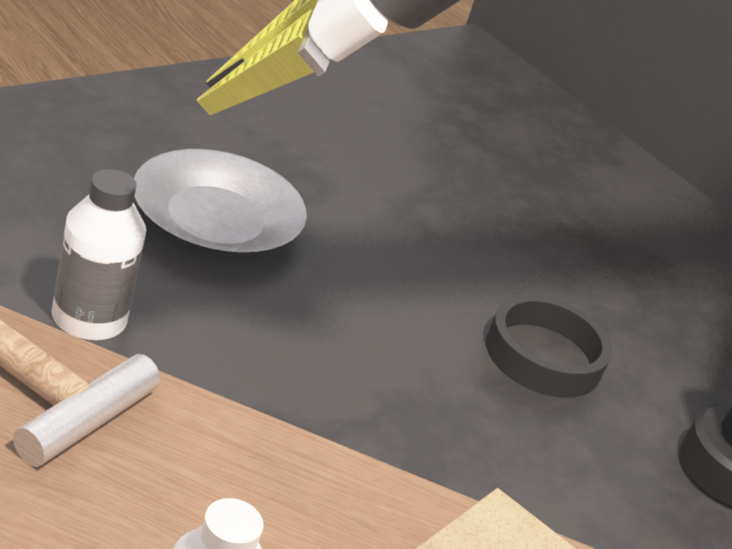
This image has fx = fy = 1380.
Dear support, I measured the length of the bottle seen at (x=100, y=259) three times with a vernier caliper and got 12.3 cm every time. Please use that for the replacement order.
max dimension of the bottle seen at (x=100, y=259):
12.3 cm
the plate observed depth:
113.1 cm
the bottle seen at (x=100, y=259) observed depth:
92.4 cm
